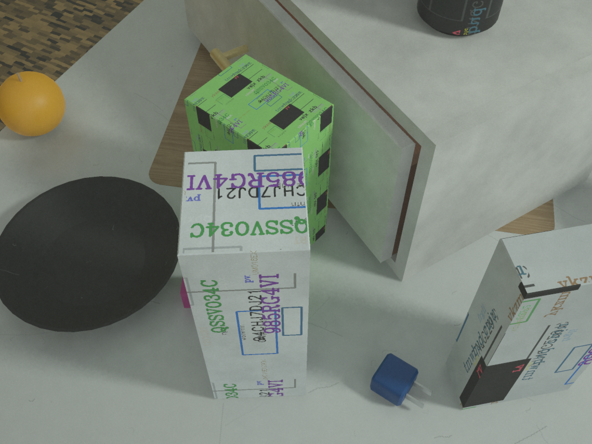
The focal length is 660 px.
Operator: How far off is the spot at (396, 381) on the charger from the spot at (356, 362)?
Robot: 45mm
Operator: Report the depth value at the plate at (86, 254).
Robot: 603mm
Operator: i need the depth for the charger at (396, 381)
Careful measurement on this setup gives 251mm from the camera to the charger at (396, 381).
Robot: 251mm
